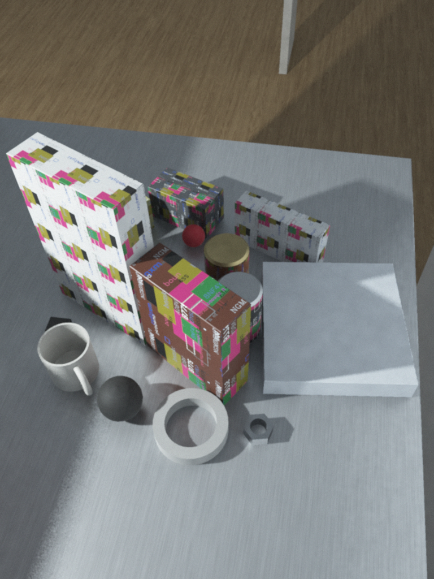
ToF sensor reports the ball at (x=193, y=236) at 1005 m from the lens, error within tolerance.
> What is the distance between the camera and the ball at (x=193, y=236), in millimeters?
It looks closer to 1005 mm, so I'd double-check that 1005 m.
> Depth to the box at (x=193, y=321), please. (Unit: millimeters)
roughly 709 mm
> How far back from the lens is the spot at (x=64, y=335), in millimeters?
roughly 859 mm
